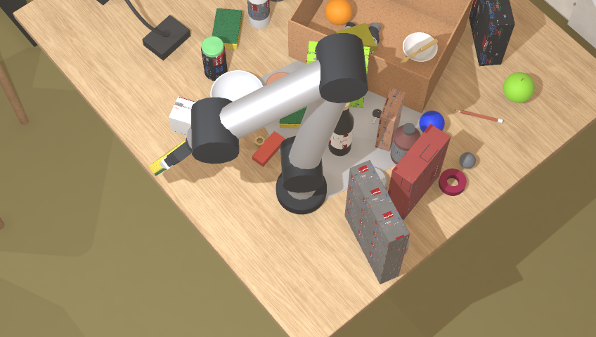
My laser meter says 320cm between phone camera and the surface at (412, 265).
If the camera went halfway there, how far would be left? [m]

1.6 meters

